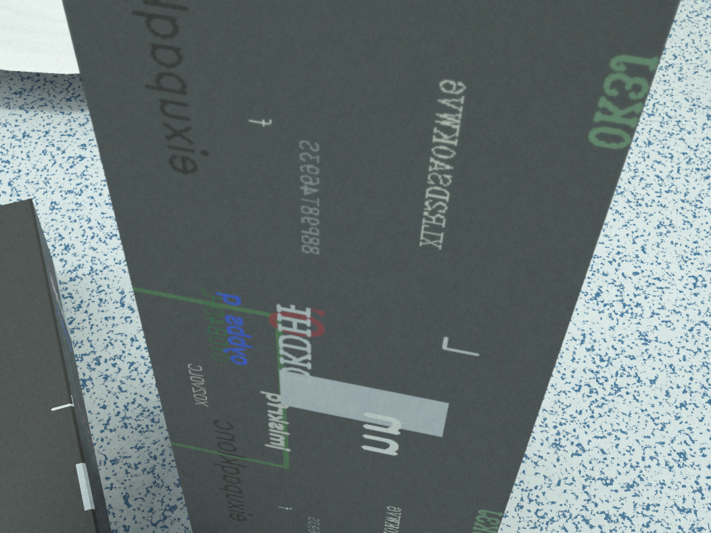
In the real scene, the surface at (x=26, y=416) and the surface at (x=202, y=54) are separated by 16.4cm, point to point.
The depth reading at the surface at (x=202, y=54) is 12.8cm.
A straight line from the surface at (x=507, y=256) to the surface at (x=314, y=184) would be 2.9cm long.
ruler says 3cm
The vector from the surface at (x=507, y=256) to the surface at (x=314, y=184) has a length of 3cm.
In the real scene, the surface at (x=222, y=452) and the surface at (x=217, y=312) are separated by 5.4cm, point to point.
